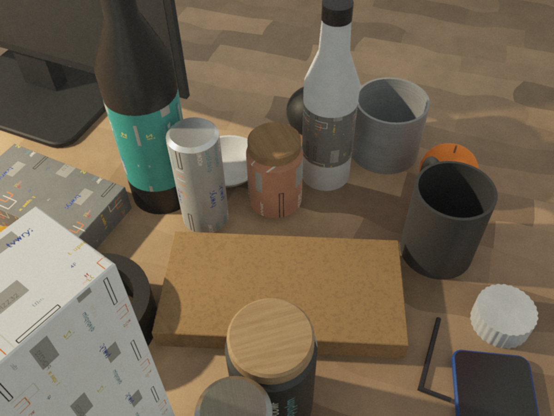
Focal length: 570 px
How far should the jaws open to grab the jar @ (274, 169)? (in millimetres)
Approx. 60 millimetres.
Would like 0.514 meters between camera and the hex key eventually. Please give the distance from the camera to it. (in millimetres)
Approx. 541 millimetres.
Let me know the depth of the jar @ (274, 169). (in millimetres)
Approx. 602 millimetres.
